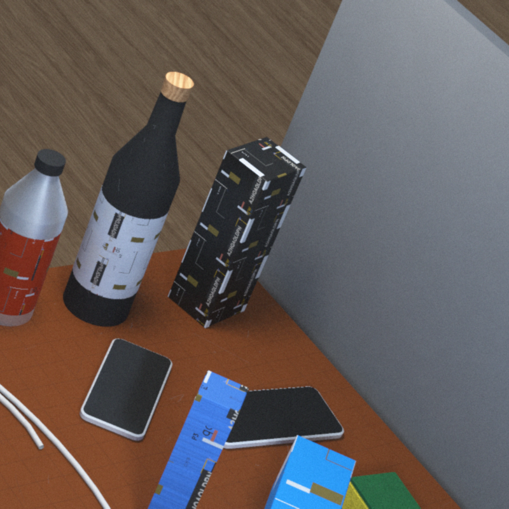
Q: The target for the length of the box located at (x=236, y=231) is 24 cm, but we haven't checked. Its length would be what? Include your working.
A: Depth ≈ 197.3 cm
Endpoints: (196, 320), (273, 142)
Size in the image = √((273 − 196)² + (320 − 142)²) = 194 px
Focal length ≈ 1760 px
Real size = depth × size in the image / focal length = 197.3 × 194 / 1760 = 21.7 cm
